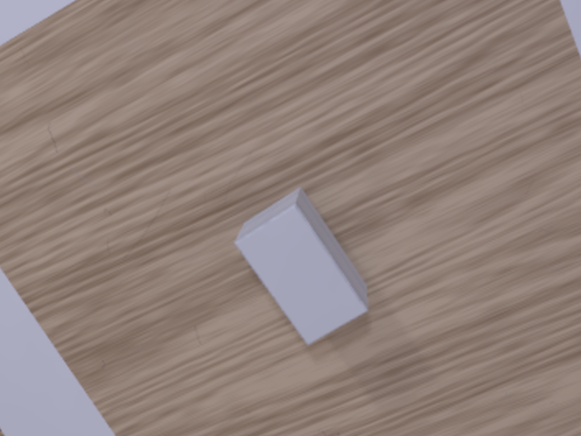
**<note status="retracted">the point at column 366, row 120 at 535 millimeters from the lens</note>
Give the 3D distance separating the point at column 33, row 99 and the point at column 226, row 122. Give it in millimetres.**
83 millimeters.

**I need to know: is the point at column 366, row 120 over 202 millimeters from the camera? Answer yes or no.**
Yes.

